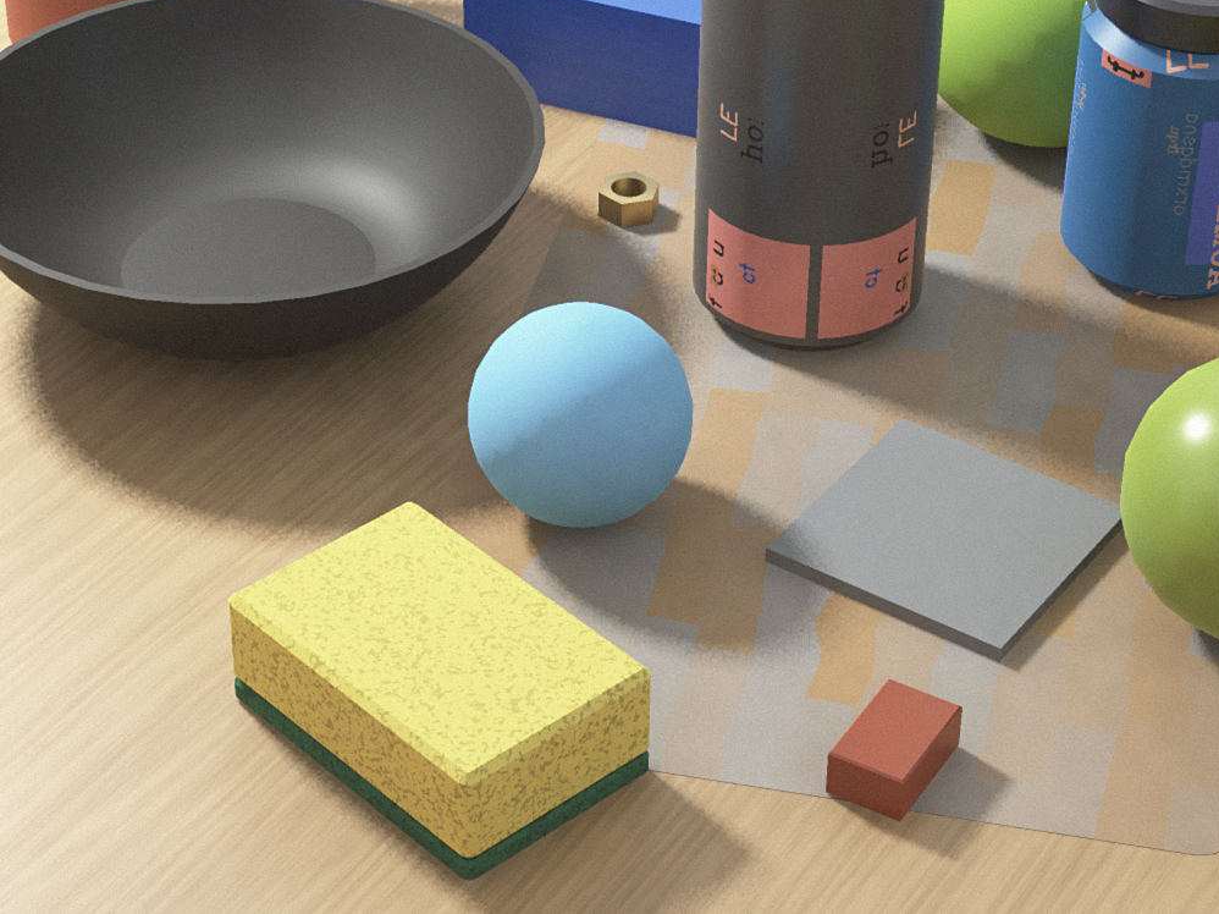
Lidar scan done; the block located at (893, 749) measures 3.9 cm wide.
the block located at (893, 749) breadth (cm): 3.9
